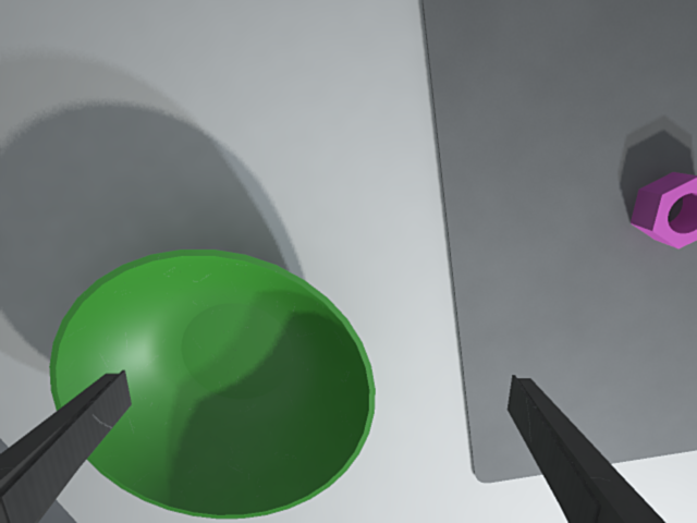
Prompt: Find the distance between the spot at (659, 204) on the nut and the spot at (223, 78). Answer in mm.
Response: 223

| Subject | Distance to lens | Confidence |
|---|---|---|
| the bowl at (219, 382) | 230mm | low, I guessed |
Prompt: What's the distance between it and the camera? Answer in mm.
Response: 248

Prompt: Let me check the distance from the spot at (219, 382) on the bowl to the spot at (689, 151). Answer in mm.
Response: 290

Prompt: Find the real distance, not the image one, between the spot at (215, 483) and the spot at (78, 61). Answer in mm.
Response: 234

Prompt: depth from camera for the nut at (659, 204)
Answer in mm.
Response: 201

